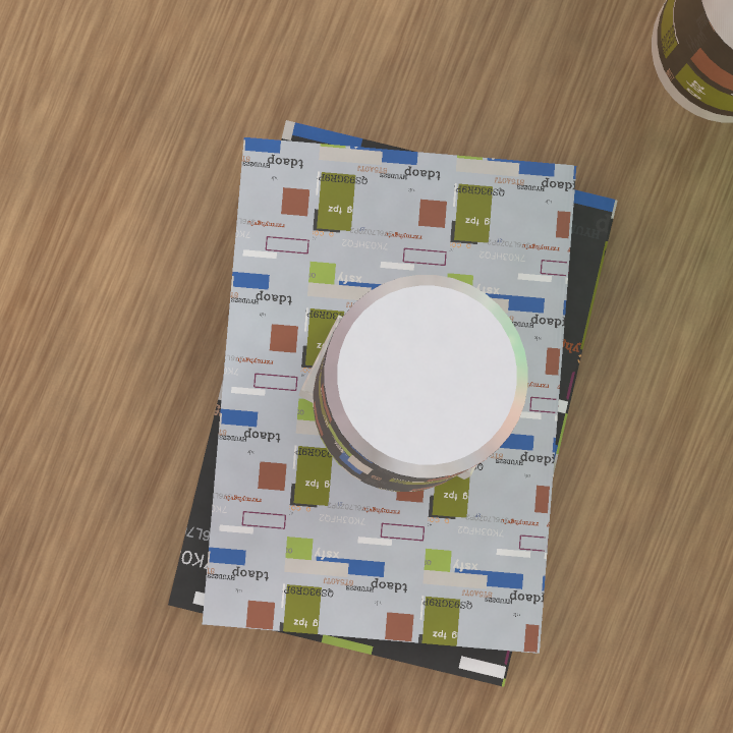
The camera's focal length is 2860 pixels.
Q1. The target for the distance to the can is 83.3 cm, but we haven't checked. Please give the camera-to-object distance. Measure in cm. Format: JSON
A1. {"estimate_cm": 92}

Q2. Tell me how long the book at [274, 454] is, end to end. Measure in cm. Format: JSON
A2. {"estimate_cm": 18.4}

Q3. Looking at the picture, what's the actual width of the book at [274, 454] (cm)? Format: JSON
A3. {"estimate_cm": 12.6}

